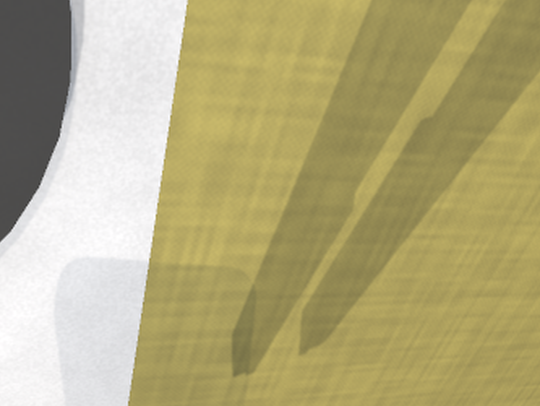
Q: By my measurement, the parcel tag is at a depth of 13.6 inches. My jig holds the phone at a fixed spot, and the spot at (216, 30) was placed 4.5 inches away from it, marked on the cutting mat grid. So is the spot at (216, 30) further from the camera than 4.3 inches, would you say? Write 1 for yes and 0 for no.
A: 1
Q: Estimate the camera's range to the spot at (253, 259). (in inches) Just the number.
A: 5.8
